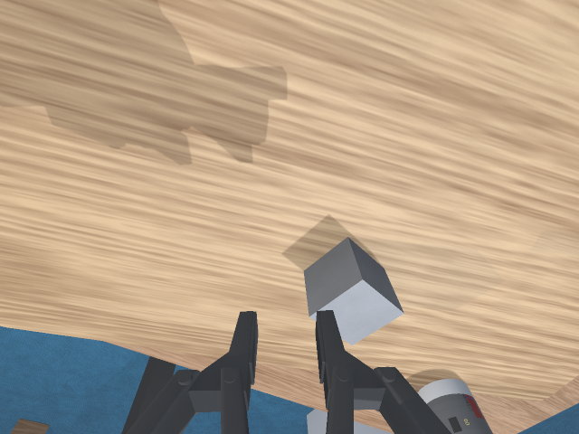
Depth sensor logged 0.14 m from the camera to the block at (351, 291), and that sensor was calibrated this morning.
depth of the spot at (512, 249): 0.17 m
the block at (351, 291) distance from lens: 0.14 m
